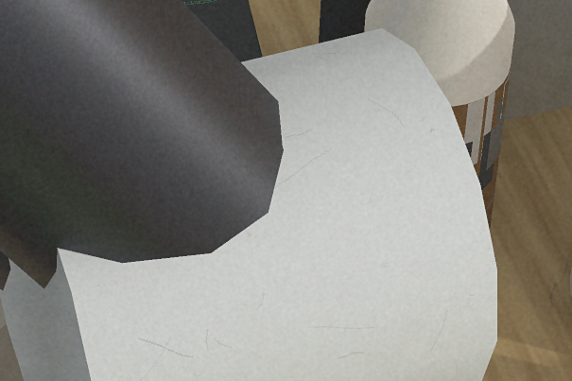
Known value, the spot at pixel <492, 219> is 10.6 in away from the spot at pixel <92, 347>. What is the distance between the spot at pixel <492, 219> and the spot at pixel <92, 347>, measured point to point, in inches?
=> 10.6 in.
